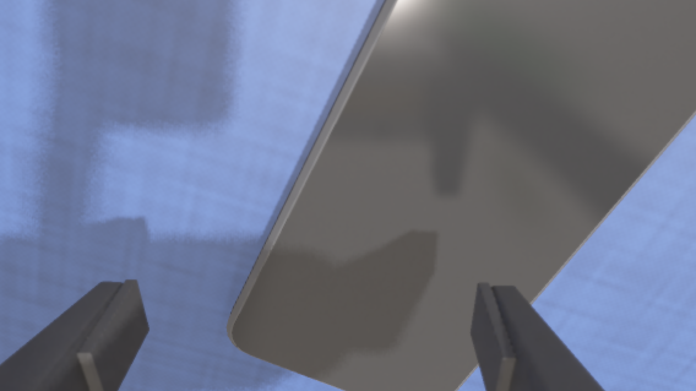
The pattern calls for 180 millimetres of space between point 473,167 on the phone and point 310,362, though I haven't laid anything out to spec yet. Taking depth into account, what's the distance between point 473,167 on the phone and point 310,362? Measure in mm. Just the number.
76
